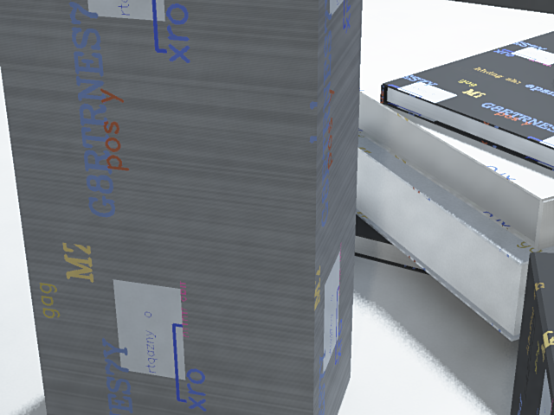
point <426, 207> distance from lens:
426 millimeters
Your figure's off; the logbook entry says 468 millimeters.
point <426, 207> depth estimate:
468 millimeters
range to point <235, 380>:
353 millimeters
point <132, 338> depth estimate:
357 millimeters
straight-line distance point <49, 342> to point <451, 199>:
191 millimeters
